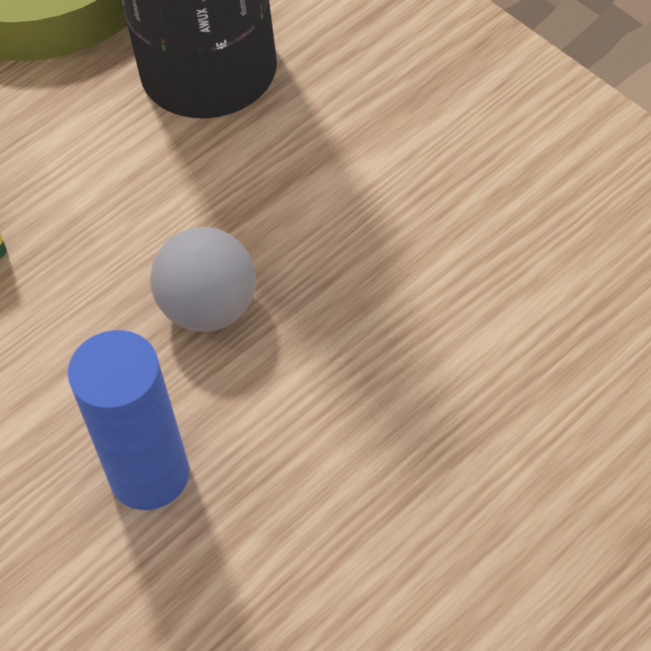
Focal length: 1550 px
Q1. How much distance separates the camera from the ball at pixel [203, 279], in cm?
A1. approx. 56.9 cm

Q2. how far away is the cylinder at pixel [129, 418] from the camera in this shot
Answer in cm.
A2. approx. 50.4 cm

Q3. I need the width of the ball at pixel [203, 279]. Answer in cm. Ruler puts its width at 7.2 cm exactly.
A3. 7.2 cm

